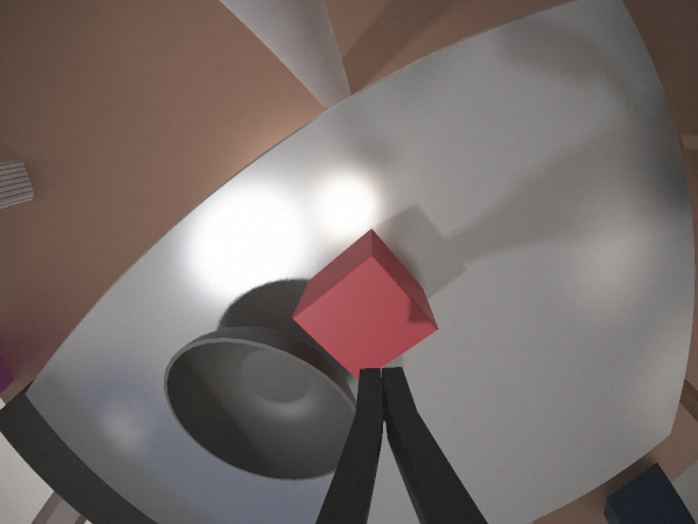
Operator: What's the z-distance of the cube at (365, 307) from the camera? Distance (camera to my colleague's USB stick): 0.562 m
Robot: approx. 0.162 m
